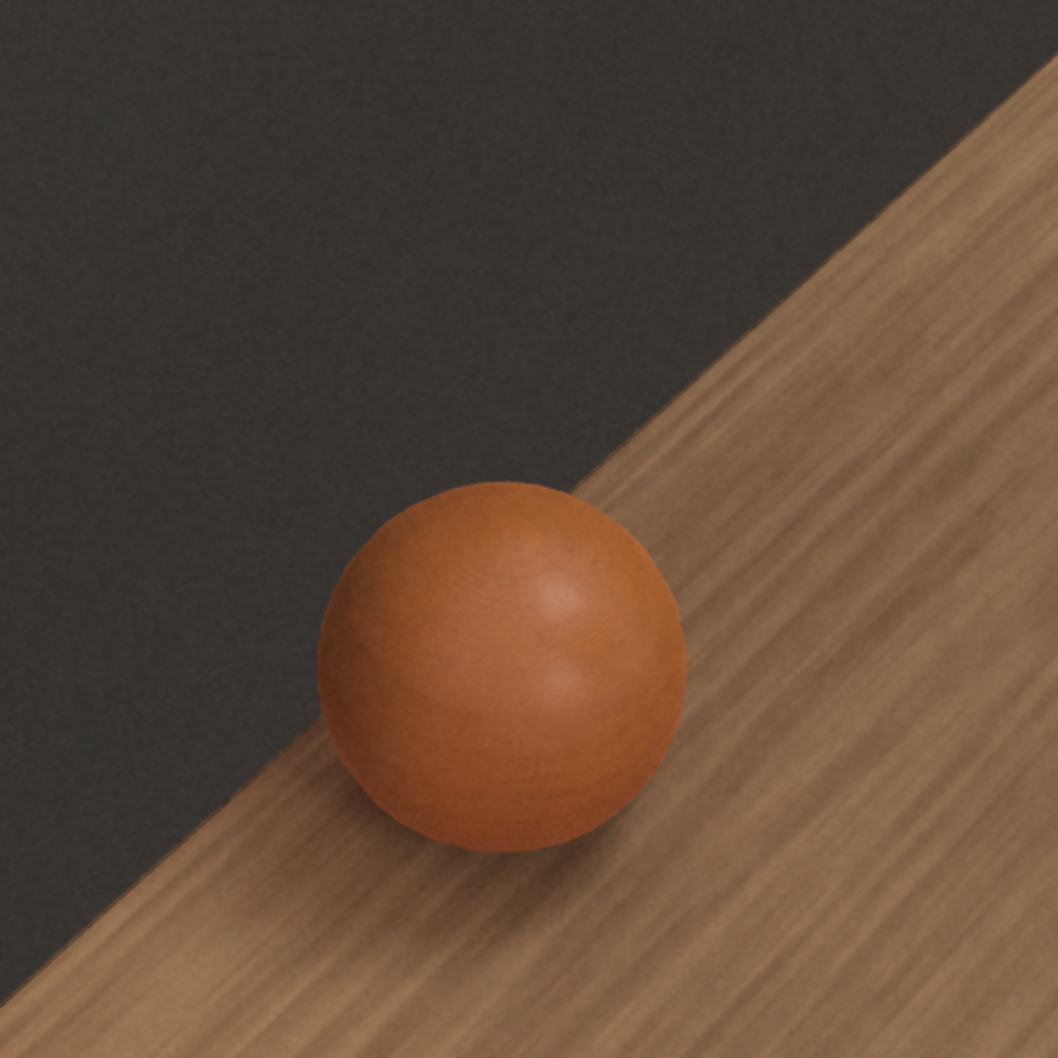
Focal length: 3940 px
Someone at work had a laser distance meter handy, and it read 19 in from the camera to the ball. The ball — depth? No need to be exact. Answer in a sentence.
The ball sits 19 in from the camera.

